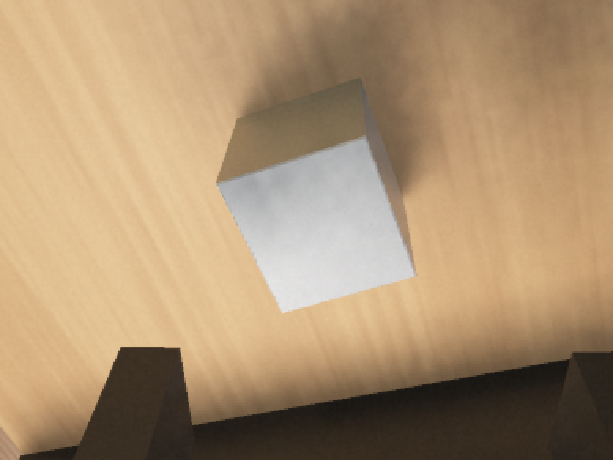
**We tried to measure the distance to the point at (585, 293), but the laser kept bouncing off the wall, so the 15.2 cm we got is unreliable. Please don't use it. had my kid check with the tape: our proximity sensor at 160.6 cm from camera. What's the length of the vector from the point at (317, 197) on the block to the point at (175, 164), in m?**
Roughly 0.054 m

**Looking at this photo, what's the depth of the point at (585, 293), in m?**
Roughly 0.198 m

